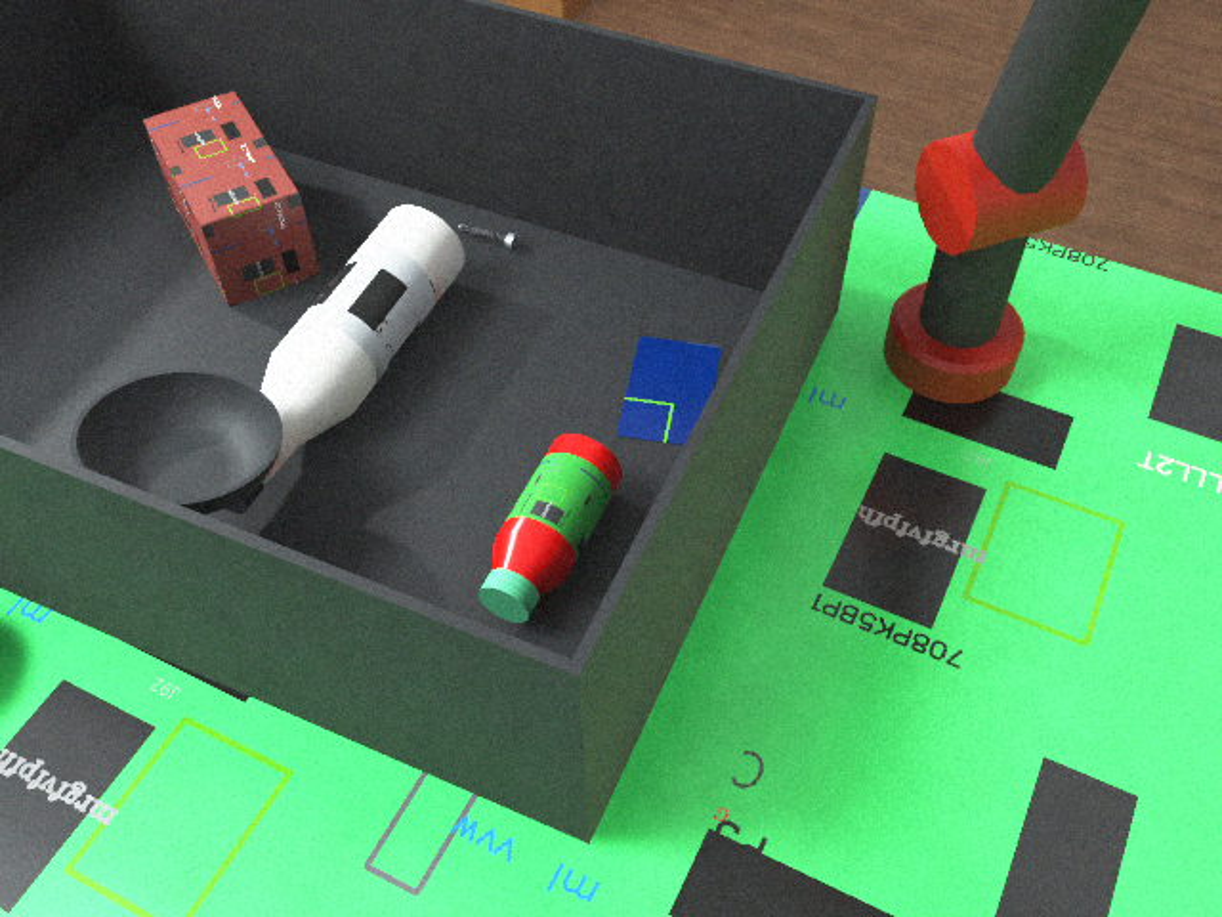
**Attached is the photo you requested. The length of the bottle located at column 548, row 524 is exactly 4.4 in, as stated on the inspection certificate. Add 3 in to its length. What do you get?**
That comes to 7.4 in.

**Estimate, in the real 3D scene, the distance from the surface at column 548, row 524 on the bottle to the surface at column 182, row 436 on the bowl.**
Straight line: 8.5 in.

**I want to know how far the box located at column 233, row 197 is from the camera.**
It's 31 in away.

